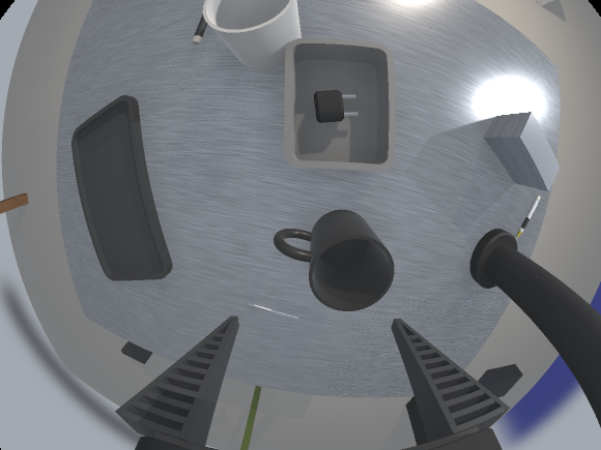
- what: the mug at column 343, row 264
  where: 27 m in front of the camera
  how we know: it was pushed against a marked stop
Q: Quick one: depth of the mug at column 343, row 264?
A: I think there's been a mix-up: it looks like 27 cm, not 27 m.
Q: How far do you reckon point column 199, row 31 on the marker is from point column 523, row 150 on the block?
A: Approximately 39.8 cm.
